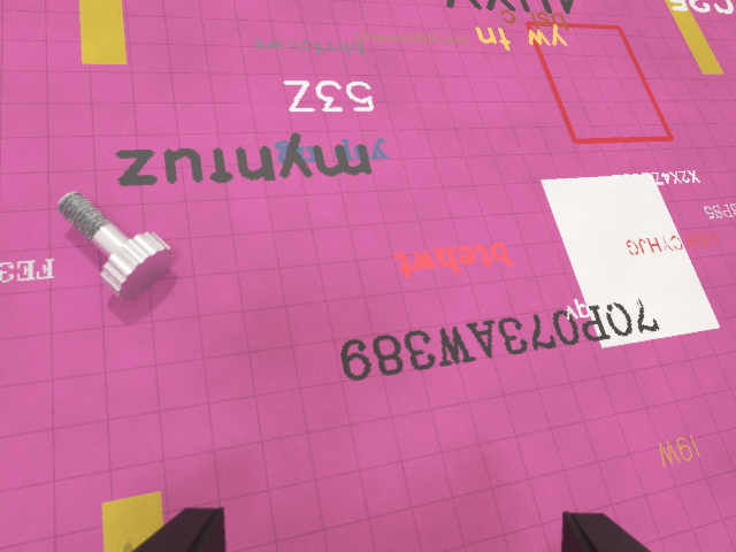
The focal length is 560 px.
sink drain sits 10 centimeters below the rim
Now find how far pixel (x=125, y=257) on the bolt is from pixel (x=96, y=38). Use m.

Somewhere around 0.117 metres.

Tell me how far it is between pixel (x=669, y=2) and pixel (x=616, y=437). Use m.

Roughly 0.287 metres.

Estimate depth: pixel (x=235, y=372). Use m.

Depth: 0.199 metres.

